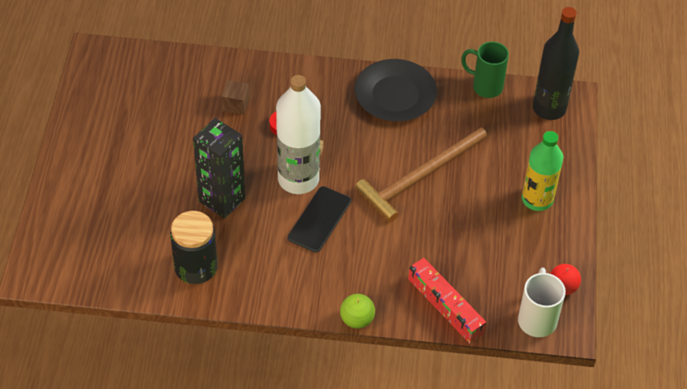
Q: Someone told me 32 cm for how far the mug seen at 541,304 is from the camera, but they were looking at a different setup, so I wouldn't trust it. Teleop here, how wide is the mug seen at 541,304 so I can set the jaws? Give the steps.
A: Distance from the camera ≈ 285.7 cm
Endpoints: (522, 298), (561, 307)
Size in the image = √((561 − 522)² + (307 − 298)²) = 40 px
Focal length ≈ 1490 px
Real size = distance from the camera × size in the image / focal length = 285.7 × 40 / 1490 = 7.7 cm
